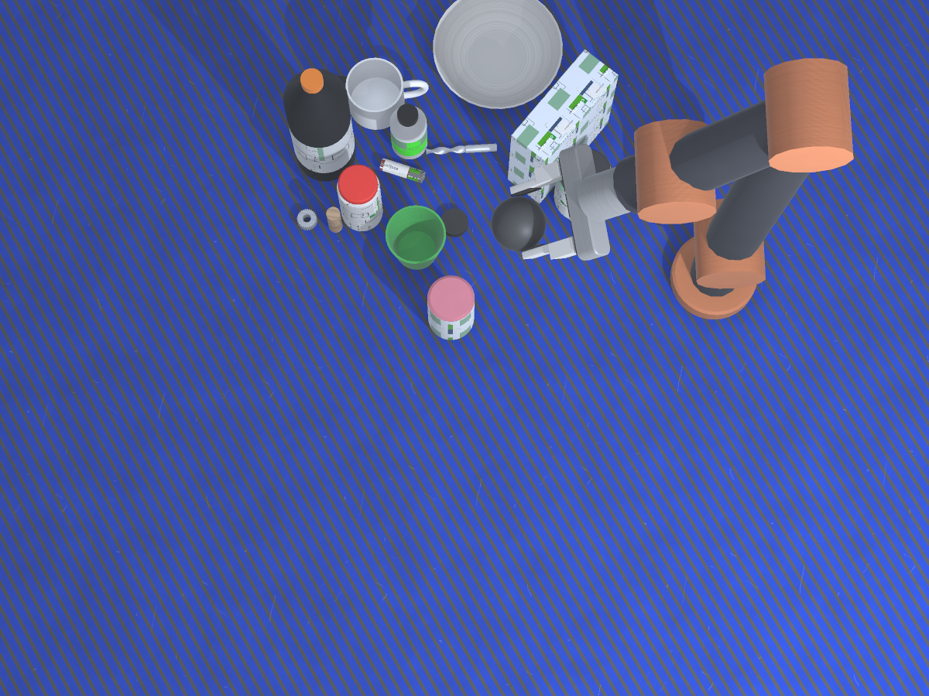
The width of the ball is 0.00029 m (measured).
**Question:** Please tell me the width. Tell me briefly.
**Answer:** I think there's been a mix-up: it looks like 0.07 m, not 0.00029 m.

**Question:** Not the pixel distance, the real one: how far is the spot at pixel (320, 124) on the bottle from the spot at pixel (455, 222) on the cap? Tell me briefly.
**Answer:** About 0.3 m, straight-line.

